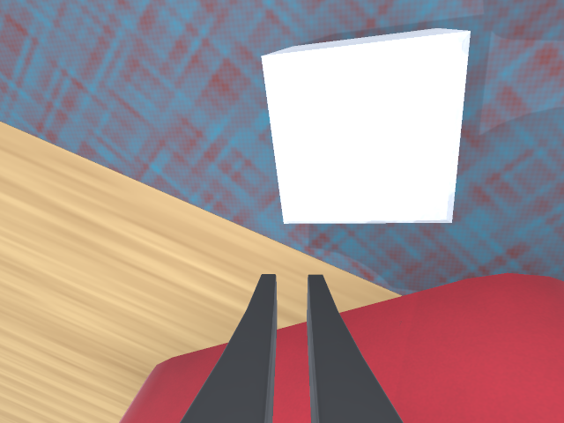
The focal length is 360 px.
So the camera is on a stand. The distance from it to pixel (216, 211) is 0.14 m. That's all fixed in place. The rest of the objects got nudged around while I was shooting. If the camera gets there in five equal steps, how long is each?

That comes to 0.028 m.

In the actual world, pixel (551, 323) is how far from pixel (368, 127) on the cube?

0.083 m

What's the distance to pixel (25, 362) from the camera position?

Depth: 0.218 m.

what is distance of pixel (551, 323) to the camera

0.104 m.

